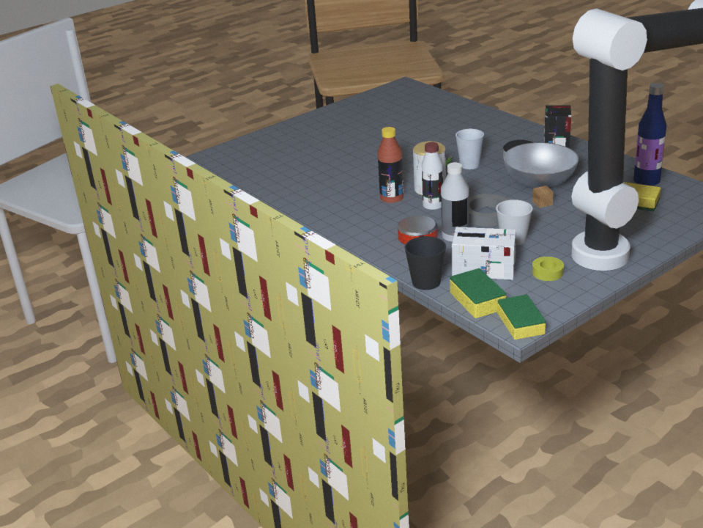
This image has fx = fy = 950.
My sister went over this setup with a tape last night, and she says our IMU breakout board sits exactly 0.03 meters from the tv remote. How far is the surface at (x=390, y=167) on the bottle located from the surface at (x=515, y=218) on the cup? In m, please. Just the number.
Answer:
0.34
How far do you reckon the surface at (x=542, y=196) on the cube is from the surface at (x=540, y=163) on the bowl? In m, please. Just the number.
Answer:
0.19
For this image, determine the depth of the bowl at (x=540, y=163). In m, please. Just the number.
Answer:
2.27
